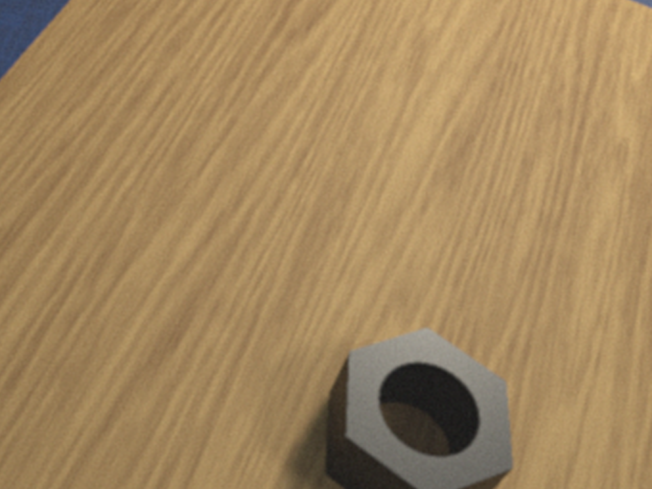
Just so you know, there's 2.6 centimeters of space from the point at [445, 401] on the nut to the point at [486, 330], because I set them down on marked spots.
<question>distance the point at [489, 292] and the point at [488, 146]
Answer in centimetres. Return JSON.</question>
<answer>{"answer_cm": 4.2}</answer>
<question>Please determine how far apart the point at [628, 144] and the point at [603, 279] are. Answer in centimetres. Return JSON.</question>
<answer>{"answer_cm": 4.5}</answer>
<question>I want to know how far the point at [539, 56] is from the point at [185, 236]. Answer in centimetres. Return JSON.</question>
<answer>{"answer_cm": 11.5}</answer>
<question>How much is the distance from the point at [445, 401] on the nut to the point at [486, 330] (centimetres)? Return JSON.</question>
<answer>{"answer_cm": 2.6}</answer>
